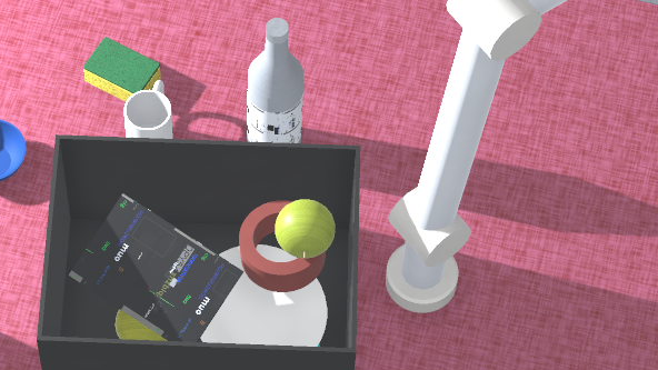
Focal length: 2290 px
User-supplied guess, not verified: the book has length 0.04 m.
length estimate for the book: 0.19 m
